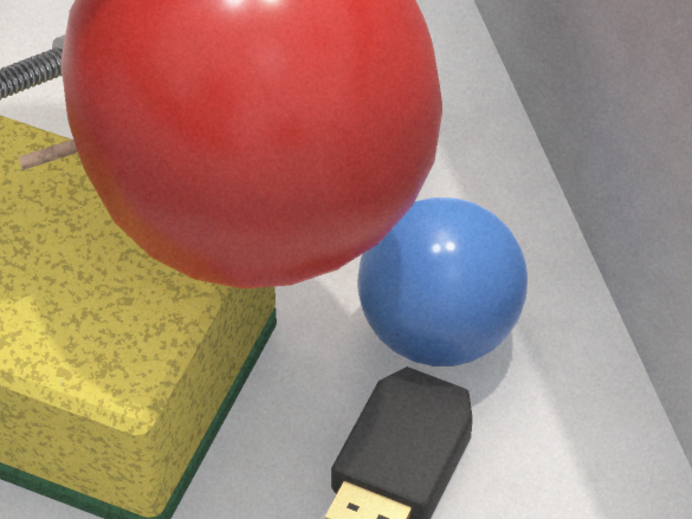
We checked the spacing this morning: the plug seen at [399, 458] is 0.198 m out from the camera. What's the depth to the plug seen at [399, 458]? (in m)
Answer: 0.198 m
